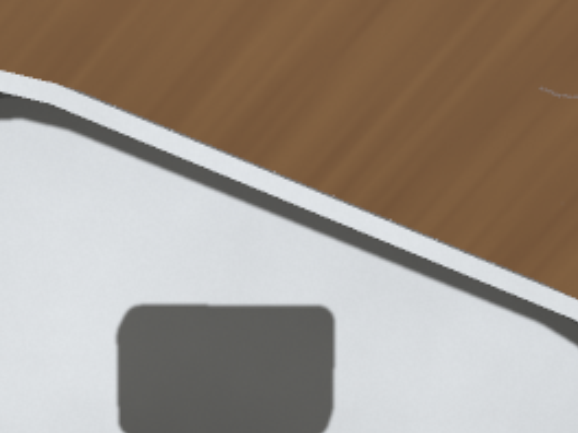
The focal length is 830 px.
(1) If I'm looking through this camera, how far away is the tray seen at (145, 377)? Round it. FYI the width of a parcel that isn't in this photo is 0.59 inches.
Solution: 8 inches
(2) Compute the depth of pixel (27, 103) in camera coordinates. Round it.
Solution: 7 inches
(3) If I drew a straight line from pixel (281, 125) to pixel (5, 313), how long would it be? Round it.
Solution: 3 inches
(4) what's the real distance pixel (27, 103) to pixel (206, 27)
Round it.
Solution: 2 inches
